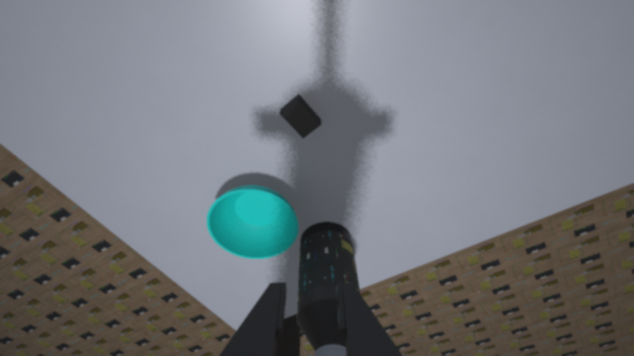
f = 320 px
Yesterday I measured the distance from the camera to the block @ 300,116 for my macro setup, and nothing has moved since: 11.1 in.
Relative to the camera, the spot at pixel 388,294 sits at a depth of 55.6 in.
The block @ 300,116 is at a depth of 11.1 in.
